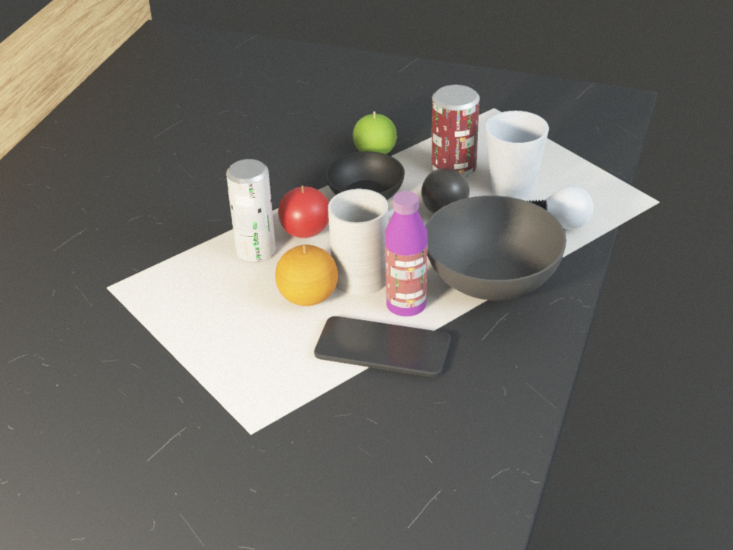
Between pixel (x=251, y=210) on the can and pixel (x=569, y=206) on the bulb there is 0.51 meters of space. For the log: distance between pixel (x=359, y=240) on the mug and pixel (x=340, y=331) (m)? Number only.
0.14
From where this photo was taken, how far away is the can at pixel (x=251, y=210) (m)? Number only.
1.78
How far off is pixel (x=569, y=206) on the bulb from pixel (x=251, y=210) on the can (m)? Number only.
0.51
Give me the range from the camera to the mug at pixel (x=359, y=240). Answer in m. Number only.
1.71
